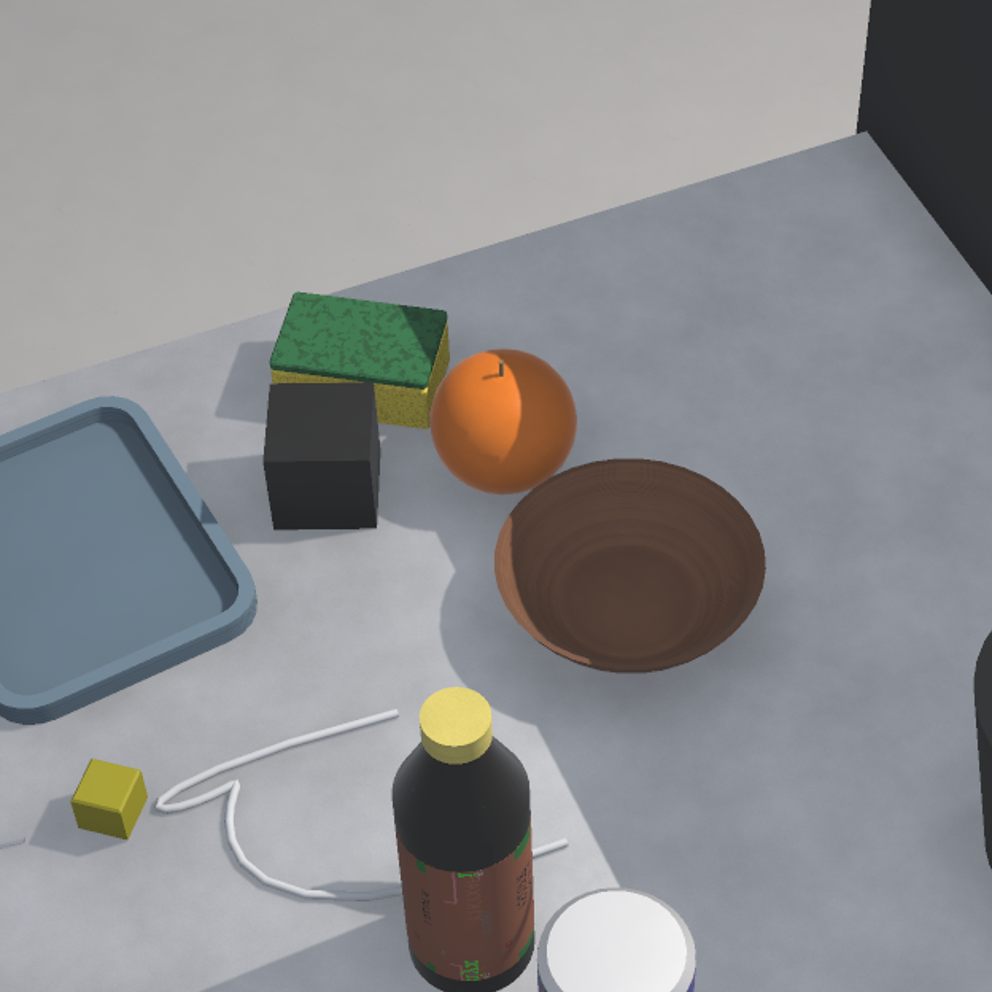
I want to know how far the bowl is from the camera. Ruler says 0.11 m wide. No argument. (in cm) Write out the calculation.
Real size = 11.0 cm (as stated)
Edges: (495, 565), (765, 565)
Size in the image = 765 - 495 = 270 px
Focal length ≈ 2440 px
Distance = focal length * real size / size in the image = 2440 * 11.0 / 270 = 99.4 cm
